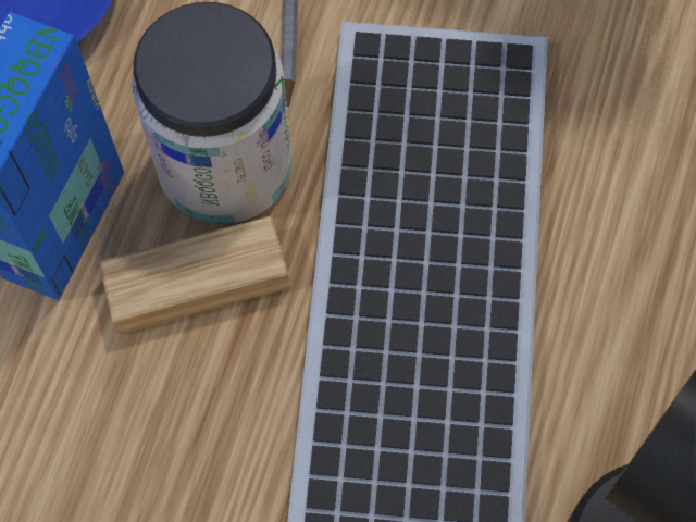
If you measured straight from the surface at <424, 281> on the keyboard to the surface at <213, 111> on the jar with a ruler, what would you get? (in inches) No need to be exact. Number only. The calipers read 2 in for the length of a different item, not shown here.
7
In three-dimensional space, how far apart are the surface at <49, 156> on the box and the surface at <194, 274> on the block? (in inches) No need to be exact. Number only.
5
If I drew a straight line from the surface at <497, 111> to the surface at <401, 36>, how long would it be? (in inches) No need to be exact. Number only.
3
